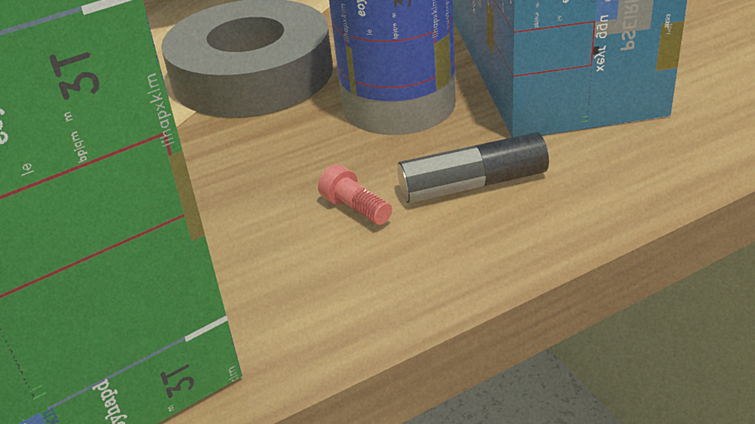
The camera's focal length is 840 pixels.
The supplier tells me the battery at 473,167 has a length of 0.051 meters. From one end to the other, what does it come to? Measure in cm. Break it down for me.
Actual size = 5.1 cm (given)
Answer: 5.1 cm
